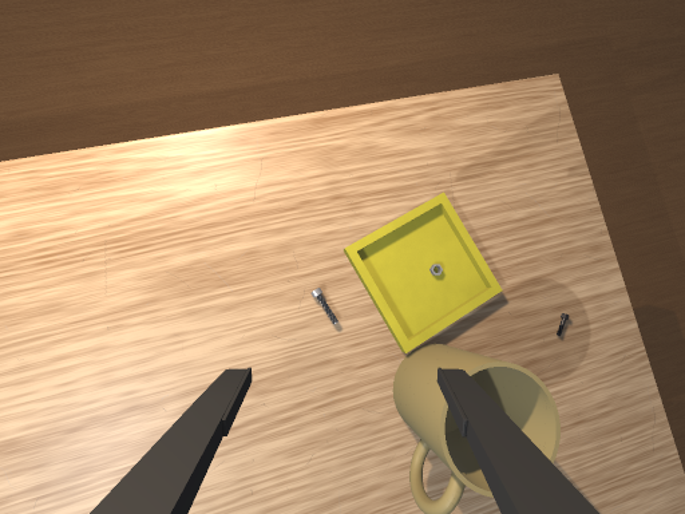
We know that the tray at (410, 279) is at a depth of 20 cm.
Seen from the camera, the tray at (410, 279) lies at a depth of 20 cm.
